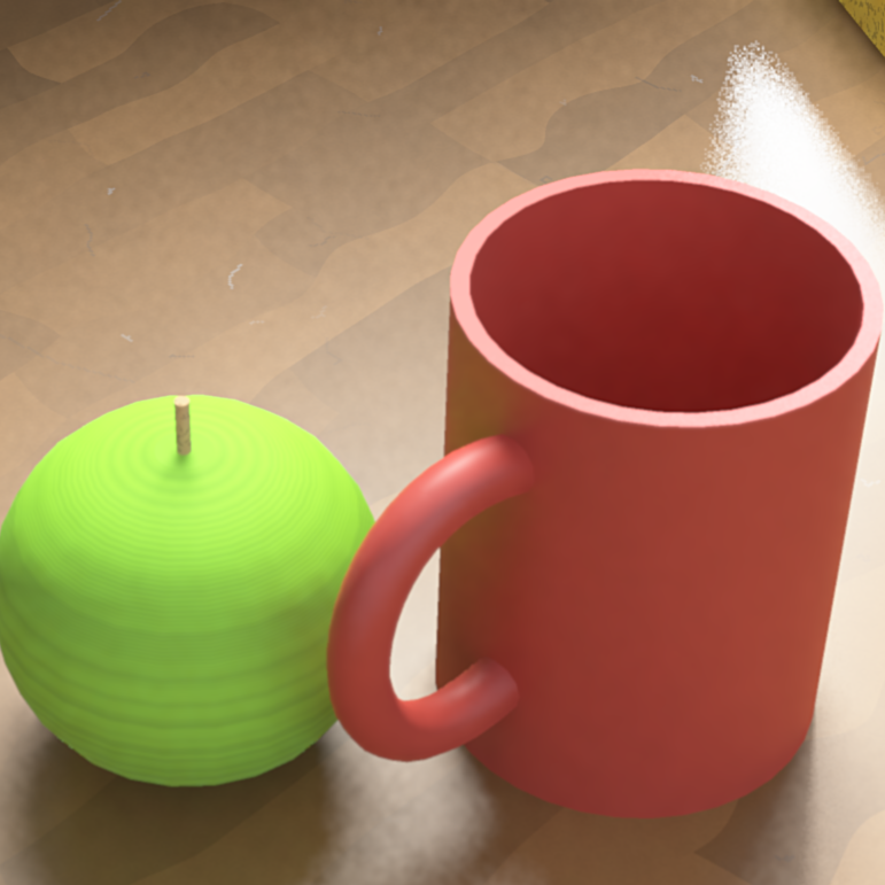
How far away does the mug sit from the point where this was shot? 39.5 centimeters.
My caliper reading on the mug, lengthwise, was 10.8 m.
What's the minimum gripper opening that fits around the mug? 6.7 centimeters.
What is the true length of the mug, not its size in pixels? I think there's been a mix-up: it looks like 10.8 centimeters, not 10.8 m.
